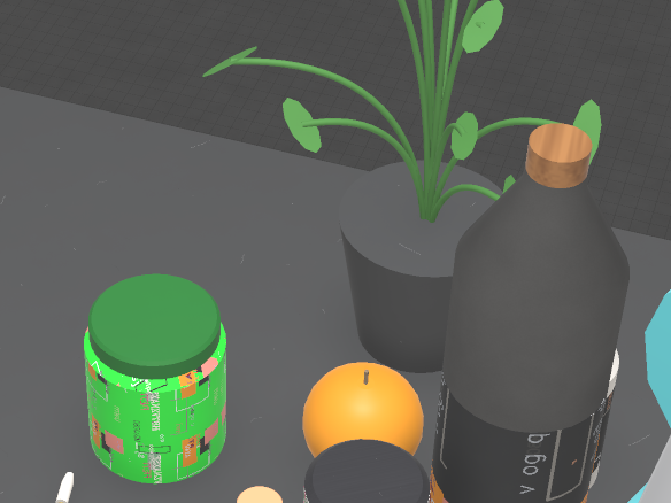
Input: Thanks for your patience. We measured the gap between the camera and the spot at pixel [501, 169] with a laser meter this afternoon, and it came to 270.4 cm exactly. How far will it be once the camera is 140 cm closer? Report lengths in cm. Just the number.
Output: 130.4
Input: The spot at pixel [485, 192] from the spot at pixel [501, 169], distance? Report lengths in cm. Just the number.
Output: 141.3
